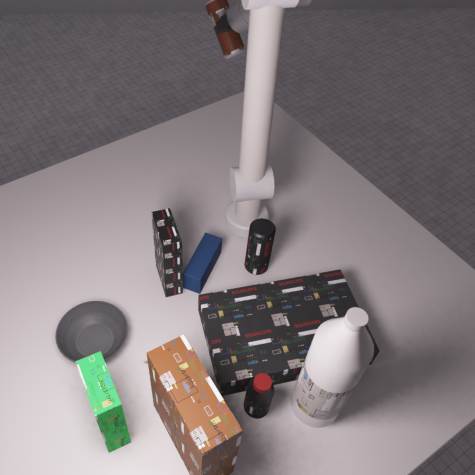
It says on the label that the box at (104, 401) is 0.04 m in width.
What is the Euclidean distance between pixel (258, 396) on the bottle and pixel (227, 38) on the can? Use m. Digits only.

0.785

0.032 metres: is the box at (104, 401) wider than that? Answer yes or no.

Yes.

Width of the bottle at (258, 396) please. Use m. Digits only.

0.042

